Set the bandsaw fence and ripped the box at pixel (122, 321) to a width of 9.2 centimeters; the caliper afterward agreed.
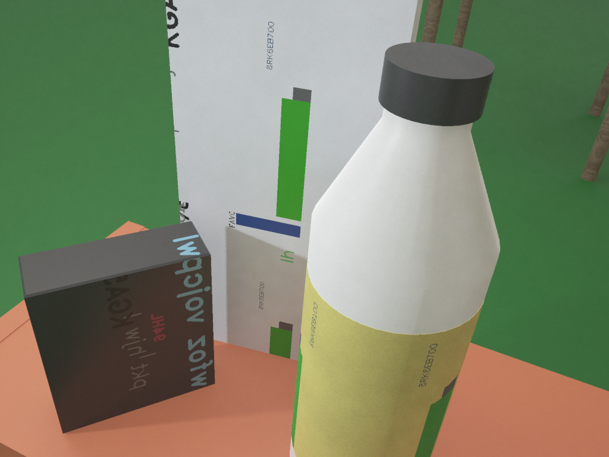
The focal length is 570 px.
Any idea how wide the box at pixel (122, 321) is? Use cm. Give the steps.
Actual size = 9.2 cm (from the question)
So the width is 9.2 cm.
